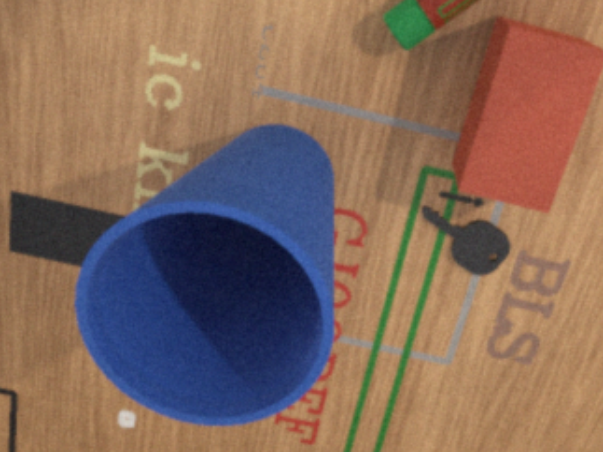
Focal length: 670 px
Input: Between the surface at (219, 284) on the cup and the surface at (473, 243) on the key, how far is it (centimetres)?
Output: About 11 centimetres, straight-line.
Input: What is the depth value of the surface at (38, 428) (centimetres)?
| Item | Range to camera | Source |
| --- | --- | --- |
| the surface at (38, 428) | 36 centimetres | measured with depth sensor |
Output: 36 centimetres.
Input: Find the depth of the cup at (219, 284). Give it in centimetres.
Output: 25.1 centimetres.
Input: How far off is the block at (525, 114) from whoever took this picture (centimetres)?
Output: 23 centimetres from the camera.
